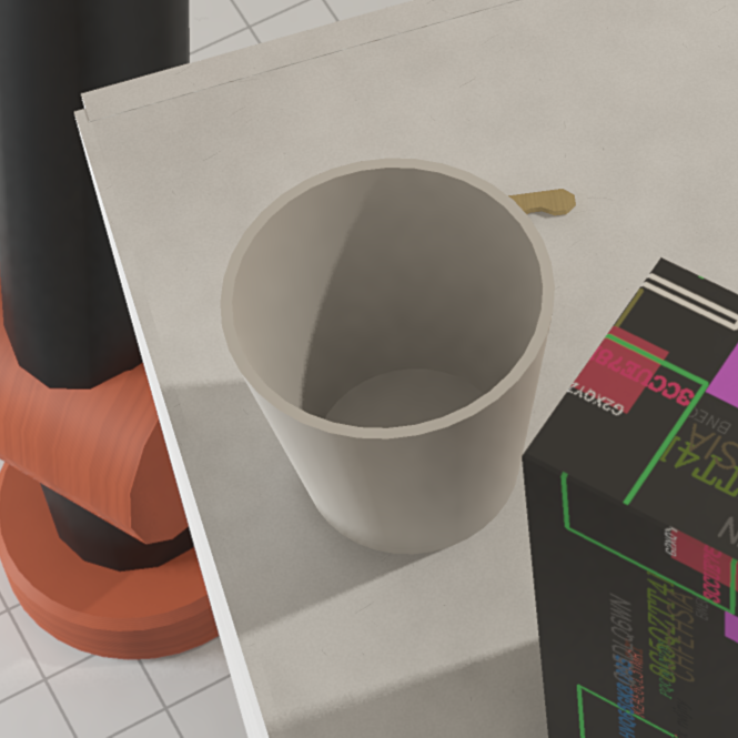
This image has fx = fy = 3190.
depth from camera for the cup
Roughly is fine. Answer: 87 centimetres
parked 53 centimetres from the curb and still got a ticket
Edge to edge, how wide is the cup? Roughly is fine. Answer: 8 centimetres
